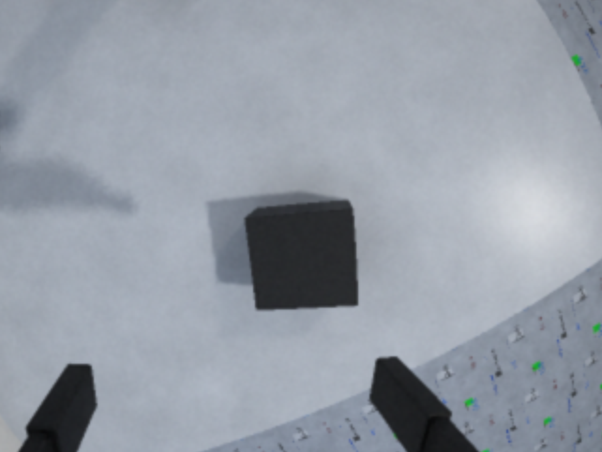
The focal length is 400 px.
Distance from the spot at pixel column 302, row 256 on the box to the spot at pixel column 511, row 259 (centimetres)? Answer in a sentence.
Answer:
From the spot at pixel column 302, row 256 on the box to the spot at pixel column 511, row 259 it is 20.9cm.
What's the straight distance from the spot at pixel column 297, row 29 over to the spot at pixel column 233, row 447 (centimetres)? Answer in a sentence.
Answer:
Between the spot at pixel column 297, row 29 and the spot at pixel column 233, row 447, the distance is 146.7cm.
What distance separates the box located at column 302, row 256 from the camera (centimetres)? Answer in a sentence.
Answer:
Relative to the camera, the box located at column 302, row 256 sits at a depth of 30.3cm.
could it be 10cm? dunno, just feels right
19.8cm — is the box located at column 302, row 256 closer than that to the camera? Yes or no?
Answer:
no
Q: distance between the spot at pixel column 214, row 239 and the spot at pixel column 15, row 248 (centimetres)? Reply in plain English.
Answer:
Straight-line distance, the spot at pixel column 214, row 239 to the spot at pixel column 15, row 248: 25.2cm.
